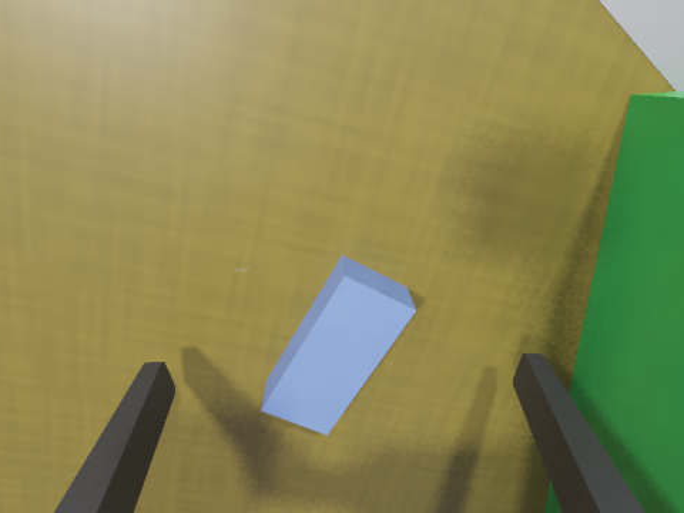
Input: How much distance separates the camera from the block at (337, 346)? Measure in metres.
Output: 0.12 metres
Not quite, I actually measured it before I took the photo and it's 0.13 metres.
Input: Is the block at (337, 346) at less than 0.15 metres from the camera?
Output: yes
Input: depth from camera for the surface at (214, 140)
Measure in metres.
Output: 0.12 metres
